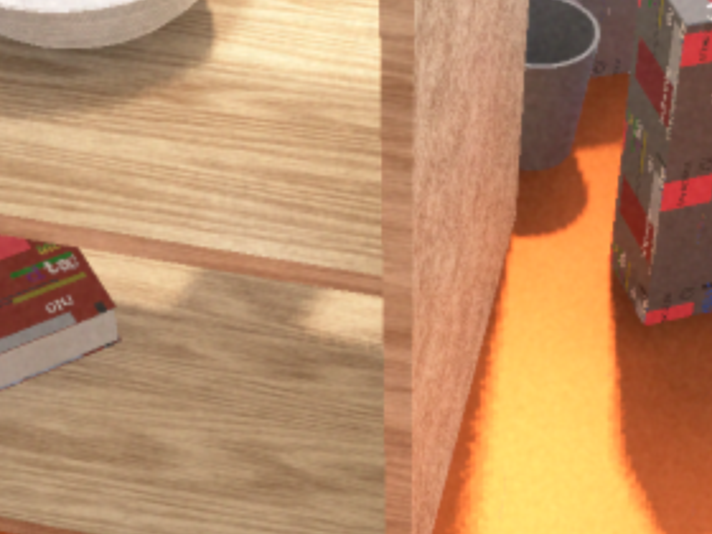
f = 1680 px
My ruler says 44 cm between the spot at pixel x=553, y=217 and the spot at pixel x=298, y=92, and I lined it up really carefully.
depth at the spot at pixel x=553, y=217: 144.9 cm
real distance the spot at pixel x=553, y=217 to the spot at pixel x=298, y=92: 44 cm
